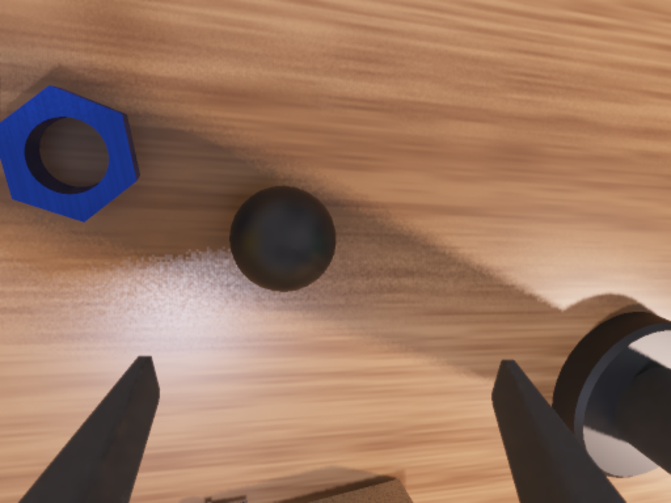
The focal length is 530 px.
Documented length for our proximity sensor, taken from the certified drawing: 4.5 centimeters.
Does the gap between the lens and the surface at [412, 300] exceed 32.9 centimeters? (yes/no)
no
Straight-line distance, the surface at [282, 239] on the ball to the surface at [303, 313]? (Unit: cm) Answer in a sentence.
It comes to 6 centimeters.
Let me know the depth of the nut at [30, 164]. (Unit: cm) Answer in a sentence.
It's roughly 17.3 centimeters from the lens.
